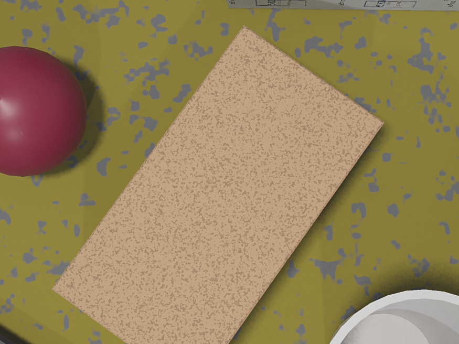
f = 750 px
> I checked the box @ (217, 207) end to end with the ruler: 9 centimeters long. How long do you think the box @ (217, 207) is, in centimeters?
9
